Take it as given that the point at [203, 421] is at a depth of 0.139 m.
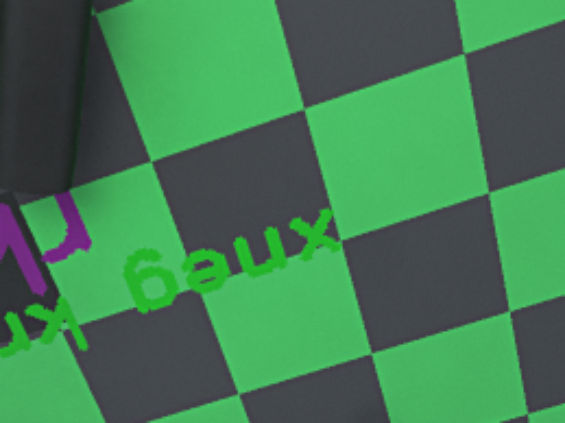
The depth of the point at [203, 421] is 0.139 m.
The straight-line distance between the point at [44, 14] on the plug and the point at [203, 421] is 0.078 m.
